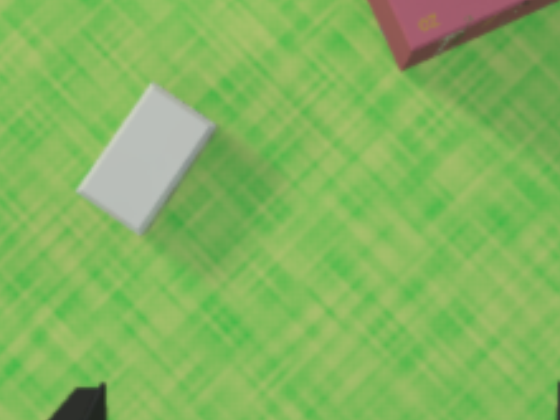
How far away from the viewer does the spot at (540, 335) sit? 26.3 centimetres
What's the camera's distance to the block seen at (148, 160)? 25.7 centimetres
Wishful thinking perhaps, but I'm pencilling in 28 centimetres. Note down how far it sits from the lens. 25.7 centimetres
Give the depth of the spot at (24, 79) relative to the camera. 27 centimetres
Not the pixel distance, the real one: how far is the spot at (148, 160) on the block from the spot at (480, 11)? 9.8 centimetres
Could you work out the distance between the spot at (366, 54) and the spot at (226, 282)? 7.5 centimetres
